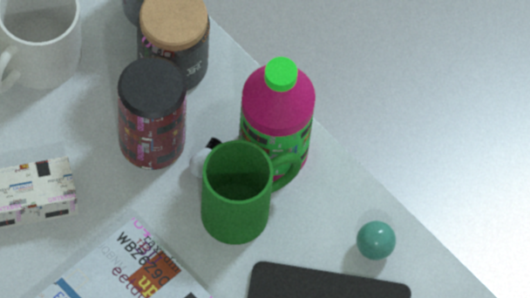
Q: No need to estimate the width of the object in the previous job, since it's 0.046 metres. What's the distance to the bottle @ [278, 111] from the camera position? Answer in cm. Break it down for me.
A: Actual size ≈ 6.9 cm
Edge pixels: (241, 105), (313, 115)
Size in the image = sqrt((313 - 241)^2 + (115 - 105)^2) = 73 px
Focal length ≈ 2510 px
Distance from the camera = focal length * actual size / size in the image = 2510 * 6.9 / 73 = 237.2 cm
